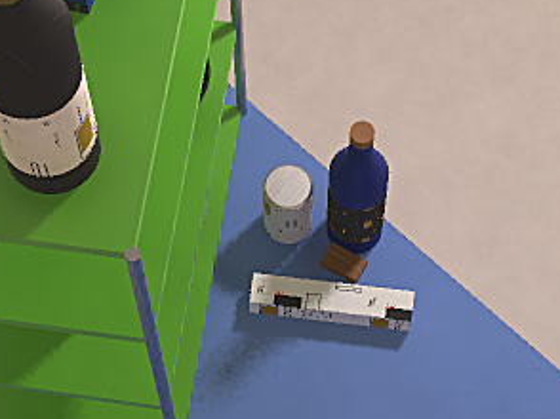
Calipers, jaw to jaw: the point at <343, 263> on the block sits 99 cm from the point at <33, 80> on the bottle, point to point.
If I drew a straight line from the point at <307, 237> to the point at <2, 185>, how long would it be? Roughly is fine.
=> 82 cm
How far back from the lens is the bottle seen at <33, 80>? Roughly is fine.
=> Depth: 140 cm.
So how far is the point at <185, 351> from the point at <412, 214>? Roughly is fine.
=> It comes to 117 cm.
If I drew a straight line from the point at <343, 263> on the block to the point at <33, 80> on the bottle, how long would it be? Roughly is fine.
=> The stated value is 99 cm.
